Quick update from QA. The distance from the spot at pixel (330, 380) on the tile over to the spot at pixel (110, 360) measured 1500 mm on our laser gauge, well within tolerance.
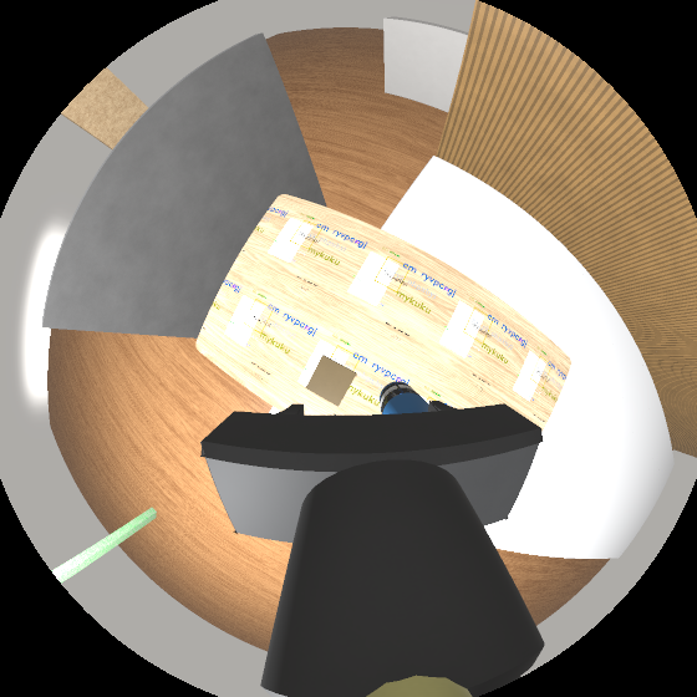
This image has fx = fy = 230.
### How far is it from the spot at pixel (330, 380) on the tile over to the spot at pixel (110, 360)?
You said it's 1500 mm.

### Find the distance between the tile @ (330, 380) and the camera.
It's 244 mm away.

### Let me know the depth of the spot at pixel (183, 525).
783 mm.

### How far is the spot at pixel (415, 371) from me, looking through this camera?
241 mm.

